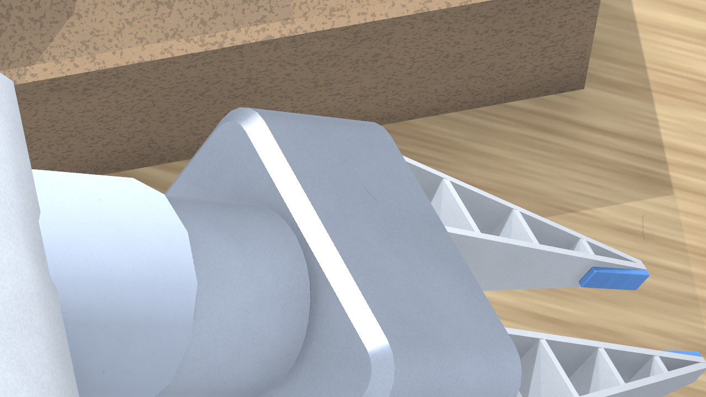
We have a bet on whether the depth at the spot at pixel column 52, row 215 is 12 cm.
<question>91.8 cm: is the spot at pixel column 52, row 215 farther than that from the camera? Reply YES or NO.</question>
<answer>NO</answer>
